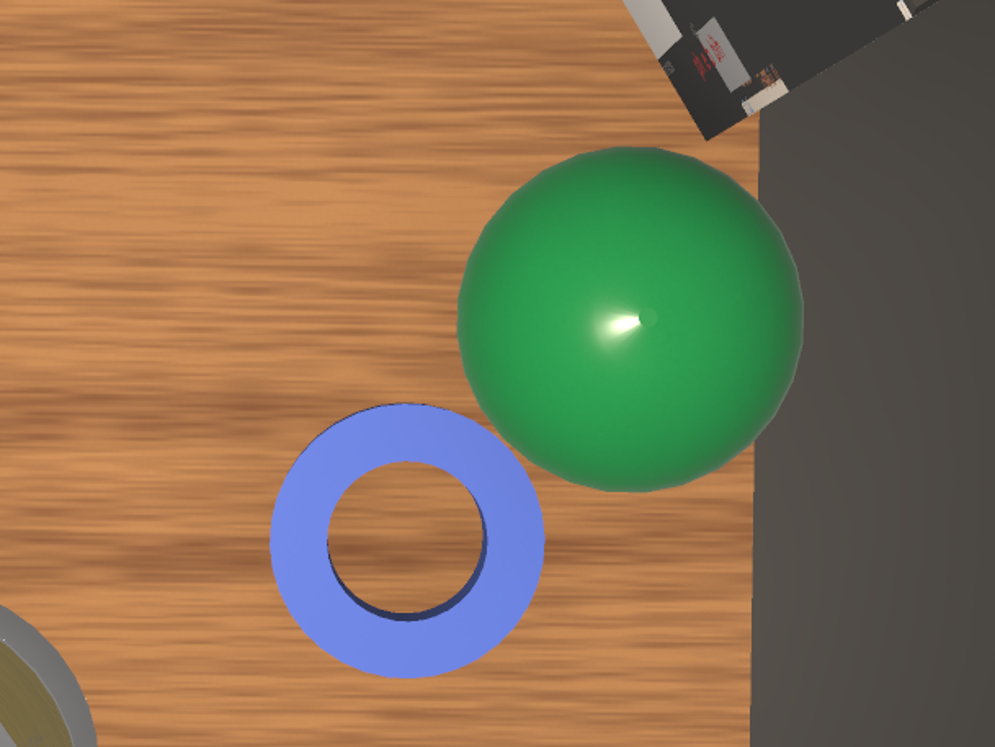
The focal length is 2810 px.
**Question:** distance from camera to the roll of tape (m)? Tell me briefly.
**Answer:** The camera sees the roll of tape at a depth of 0.559 m.

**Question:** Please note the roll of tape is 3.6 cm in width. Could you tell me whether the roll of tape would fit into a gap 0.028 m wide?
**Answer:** no

